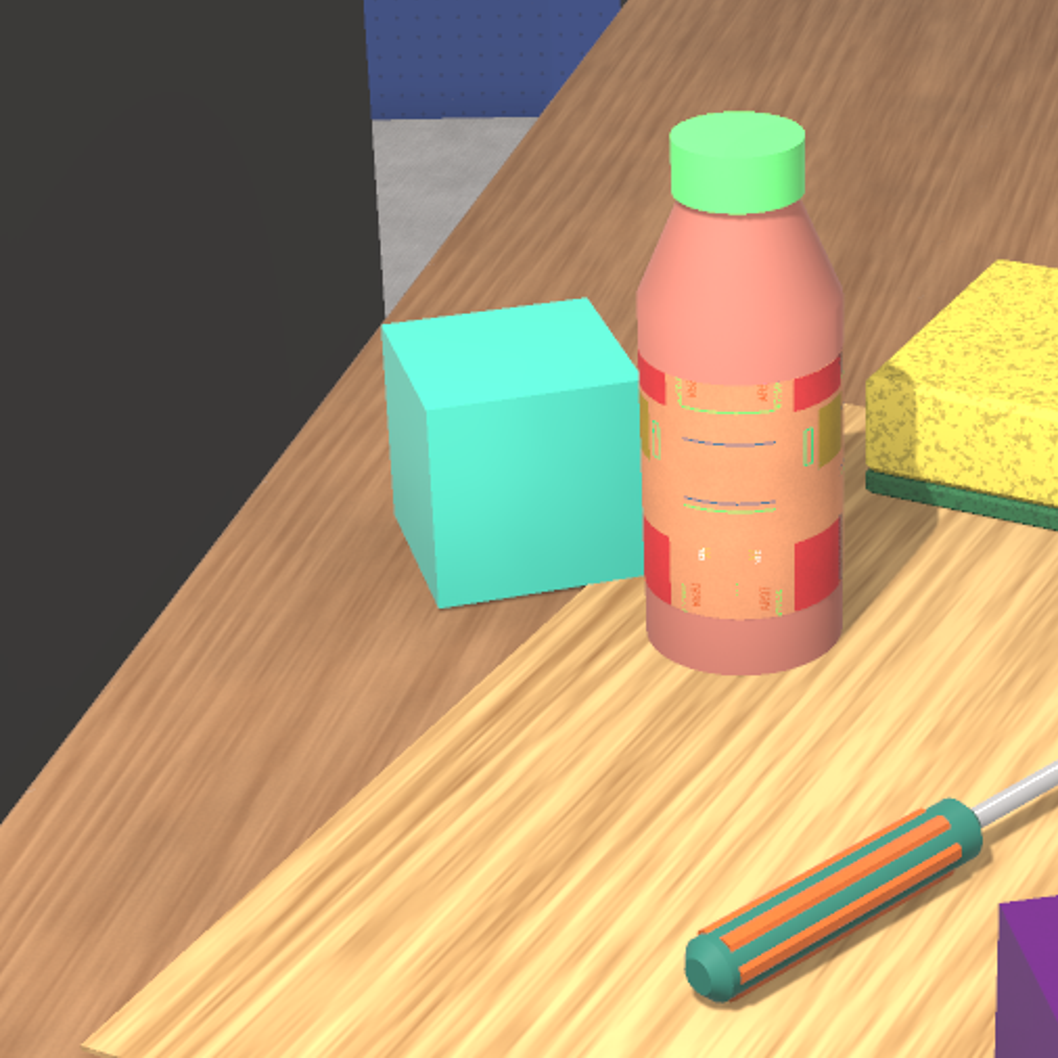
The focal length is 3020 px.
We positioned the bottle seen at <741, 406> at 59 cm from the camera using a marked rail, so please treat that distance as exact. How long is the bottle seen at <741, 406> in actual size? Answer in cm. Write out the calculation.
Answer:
Distance from the camera = 59.0 cm, as given
Edges: (739, 111), (739, 674)
Apparent size = 674 − 111 = 563 px
Real size = distance from the camera × apparent size ÷ focal length = 59.0 × 563 ÷ 3020 = 11.0 cm
